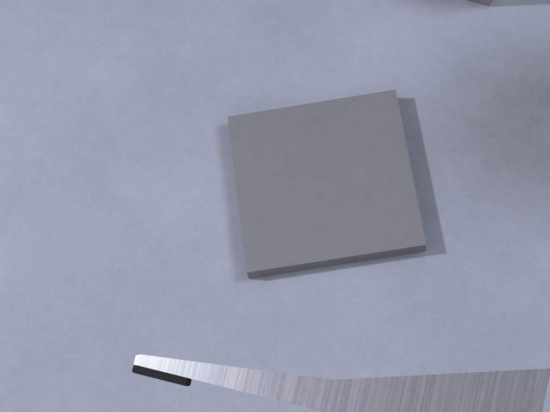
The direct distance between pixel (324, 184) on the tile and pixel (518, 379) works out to 19.9cm.
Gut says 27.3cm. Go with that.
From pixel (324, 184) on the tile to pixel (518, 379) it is 19.9cm.
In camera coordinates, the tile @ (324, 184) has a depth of 47.7cm.
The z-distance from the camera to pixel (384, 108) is 48.9cm.
